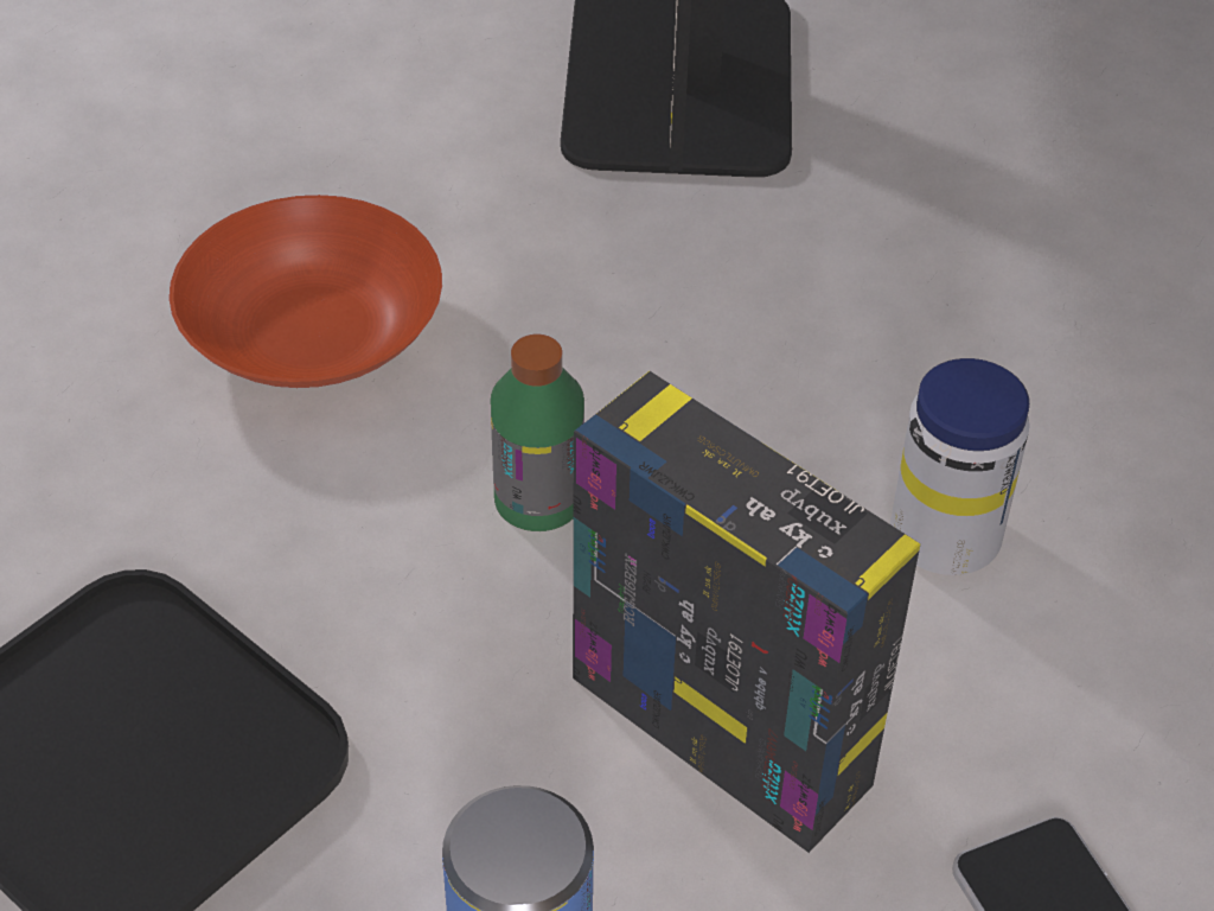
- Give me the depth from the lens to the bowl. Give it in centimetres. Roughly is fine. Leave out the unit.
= 144
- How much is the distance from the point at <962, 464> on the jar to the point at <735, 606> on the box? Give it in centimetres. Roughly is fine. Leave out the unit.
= 21
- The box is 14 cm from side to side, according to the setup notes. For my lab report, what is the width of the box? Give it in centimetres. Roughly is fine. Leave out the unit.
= 14
